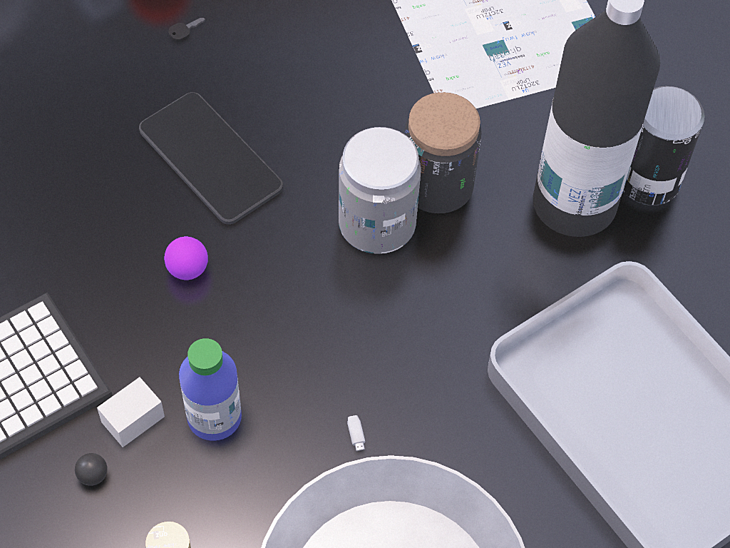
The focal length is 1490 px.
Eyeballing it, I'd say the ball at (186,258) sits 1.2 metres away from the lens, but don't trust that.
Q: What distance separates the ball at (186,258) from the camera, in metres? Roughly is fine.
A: 1.5 metres
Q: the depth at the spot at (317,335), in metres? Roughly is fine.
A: 1.5 metres
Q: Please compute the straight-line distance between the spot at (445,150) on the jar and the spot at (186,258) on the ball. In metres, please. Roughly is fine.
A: 0.3 metres
